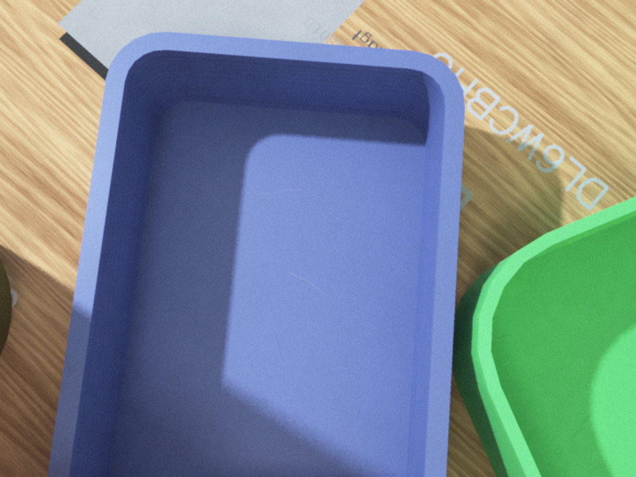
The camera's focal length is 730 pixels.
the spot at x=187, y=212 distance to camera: 26.1 cm.
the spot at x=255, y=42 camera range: 22.6 cm.
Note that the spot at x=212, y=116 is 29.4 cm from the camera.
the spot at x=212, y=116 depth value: 29.4 cm.
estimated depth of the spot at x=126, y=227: 26.2 cm.
